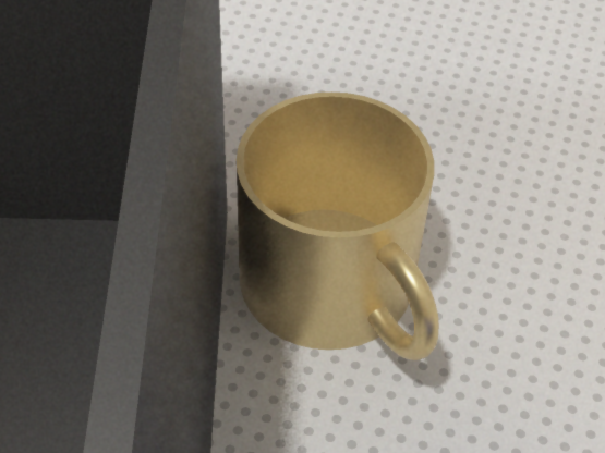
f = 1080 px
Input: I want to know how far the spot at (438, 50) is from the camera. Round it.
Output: 61 cm
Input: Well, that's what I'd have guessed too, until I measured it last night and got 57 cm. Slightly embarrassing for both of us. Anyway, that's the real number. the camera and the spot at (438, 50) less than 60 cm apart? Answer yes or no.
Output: yes
